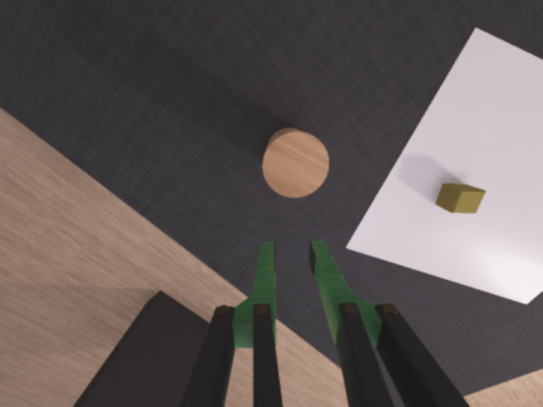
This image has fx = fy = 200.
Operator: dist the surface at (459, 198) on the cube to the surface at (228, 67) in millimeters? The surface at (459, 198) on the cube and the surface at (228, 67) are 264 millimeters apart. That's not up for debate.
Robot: 264 millimeters
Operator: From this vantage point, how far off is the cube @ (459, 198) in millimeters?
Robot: 202 millimeters
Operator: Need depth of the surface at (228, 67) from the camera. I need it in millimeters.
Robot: 184 millimeters
